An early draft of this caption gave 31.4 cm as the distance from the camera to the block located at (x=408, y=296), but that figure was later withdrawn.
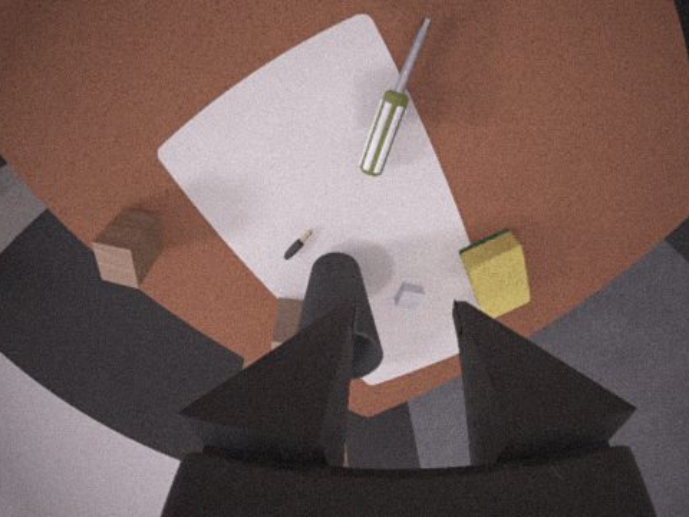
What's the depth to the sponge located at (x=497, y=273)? 30.6 cm
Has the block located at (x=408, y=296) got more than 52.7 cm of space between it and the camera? no
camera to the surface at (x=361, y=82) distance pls 22.8 cm
